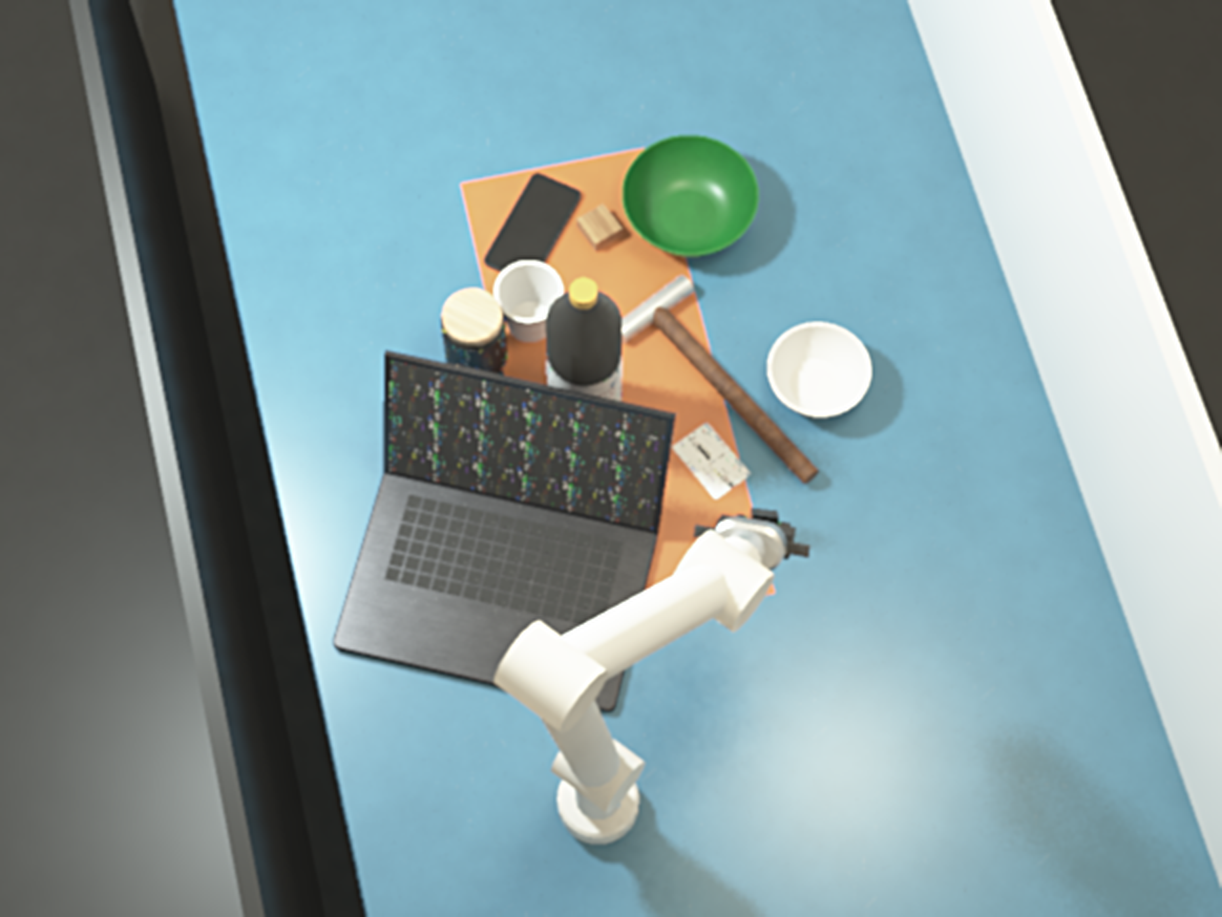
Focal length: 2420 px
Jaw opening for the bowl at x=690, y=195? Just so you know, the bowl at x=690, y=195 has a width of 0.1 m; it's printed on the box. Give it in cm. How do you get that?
Actual span = 10.0 cm (as stated)
No estimate is needed, so the answer is 10.0 cm.
